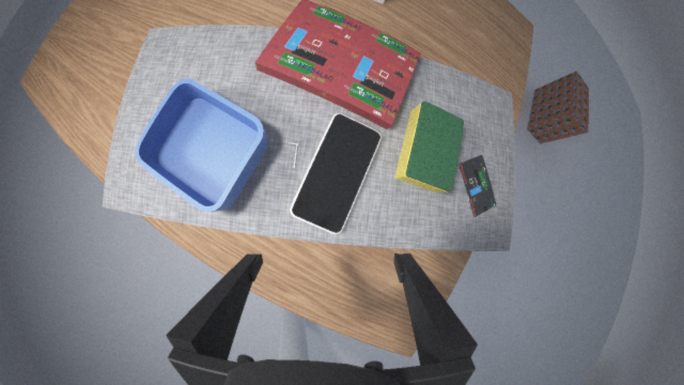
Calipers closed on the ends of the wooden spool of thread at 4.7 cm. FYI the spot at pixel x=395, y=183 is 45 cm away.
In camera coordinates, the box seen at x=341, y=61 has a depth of 41 cm.
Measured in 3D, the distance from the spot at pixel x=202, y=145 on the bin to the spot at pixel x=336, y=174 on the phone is 24 cm.
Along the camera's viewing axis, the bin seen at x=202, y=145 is 39 cm out.
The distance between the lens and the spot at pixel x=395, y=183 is 45 cm.
